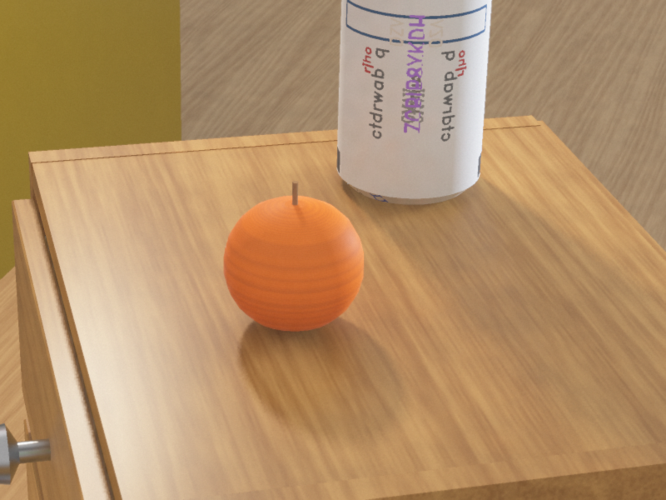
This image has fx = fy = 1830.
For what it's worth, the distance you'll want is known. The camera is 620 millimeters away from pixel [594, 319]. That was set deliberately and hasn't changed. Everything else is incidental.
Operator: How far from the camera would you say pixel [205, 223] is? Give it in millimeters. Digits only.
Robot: 680
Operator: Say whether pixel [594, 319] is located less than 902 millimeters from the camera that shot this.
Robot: Yes
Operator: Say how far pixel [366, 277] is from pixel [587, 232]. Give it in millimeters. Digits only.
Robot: 93
